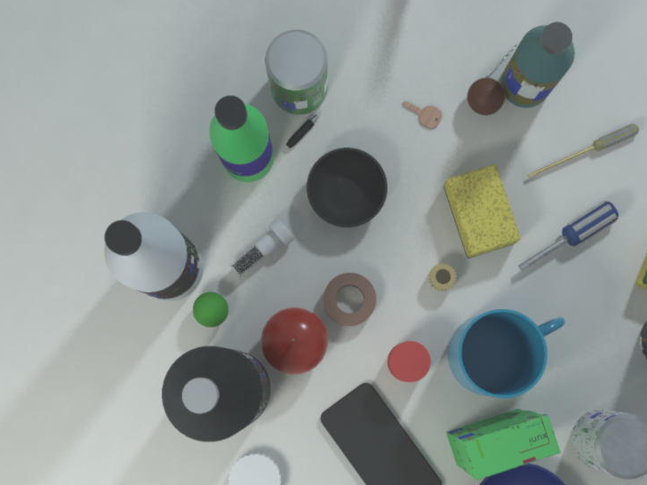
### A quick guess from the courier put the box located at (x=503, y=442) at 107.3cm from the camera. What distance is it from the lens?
around 108.9cm

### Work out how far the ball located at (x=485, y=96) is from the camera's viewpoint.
around 126.4cm

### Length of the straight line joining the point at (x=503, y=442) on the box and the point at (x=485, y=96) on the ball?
around 39.7cm

